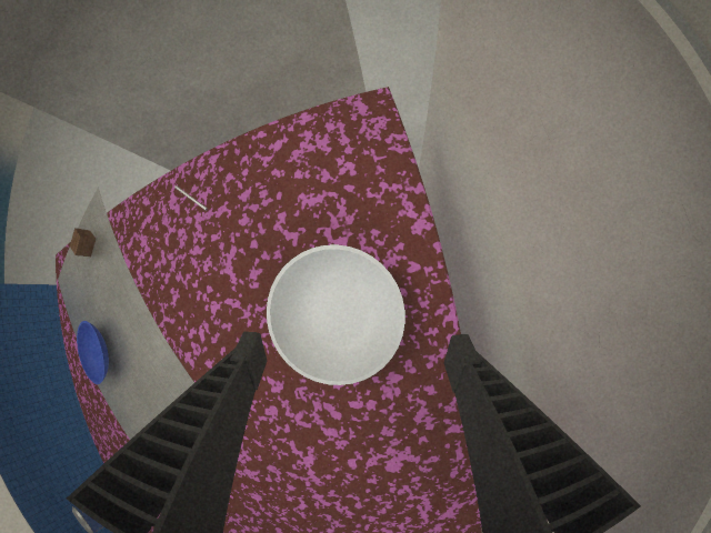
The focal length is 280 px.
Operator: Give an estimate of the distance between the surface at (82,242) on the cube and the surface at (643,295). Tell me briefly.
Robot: About 53.1 centimetres apart.
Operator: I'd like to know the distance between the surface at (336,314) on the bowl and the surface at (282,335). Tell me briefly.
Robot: 4.5 centimetres or so.
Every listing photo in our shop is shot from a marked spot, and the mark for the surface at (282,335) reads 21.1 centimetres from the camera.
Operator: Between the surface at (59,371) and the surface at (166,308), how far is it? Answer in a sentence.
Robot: It comes to 71.3 centimetres.
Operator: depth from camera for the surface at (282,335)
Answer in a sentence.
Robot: You said it's 21.1 centimetres.
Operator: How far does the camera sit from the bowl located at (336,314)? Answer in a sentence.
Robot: The camera is 22.3 centimetres from the bowl located at (336,314).
